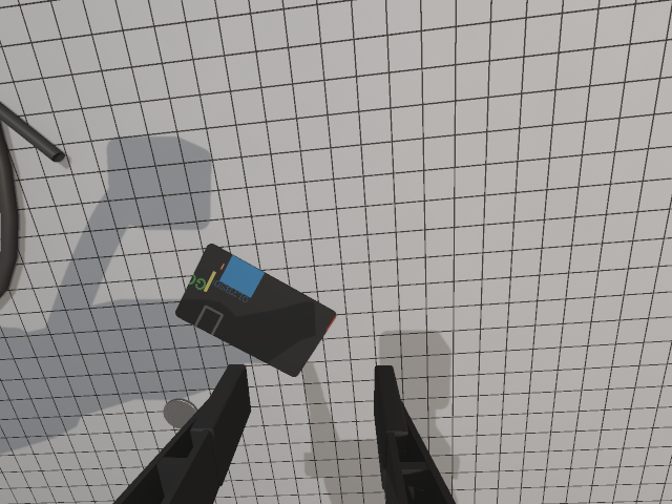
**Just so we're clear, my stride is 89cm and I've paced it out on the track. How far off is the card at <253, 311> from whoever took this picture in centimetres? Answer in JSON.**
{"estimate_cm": 17.9}

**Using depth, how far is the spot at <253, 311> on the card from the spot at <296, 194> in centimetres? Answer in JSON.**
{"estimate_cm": 7.5}

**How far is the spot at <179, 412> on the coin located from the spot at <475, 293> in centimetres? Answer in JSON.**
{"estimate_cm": 20.7}

